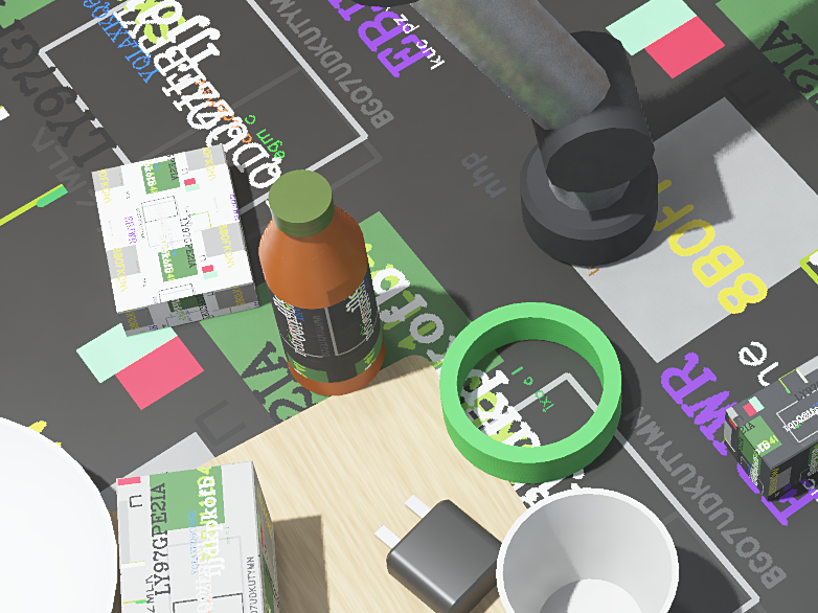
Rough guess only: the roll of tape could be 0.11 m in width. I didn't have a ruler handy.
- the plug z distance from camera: 1.16 m
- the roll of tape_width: 0.09 m
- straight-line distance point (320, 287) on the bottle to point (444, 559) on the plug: 0.15 m
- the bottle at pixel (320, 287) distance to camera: 1.14 m
